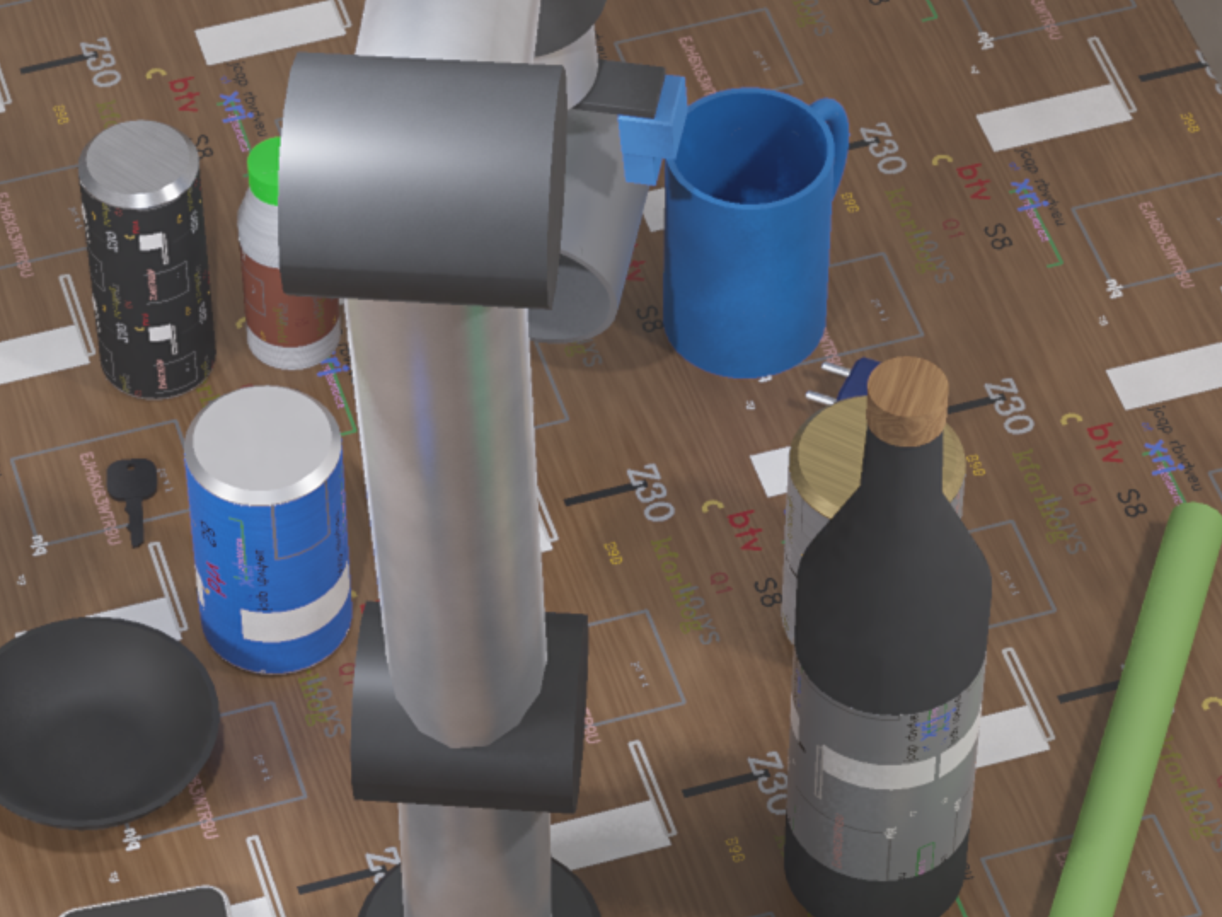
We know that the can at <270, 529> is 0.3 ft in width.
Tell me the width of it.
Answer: 0.3 ft
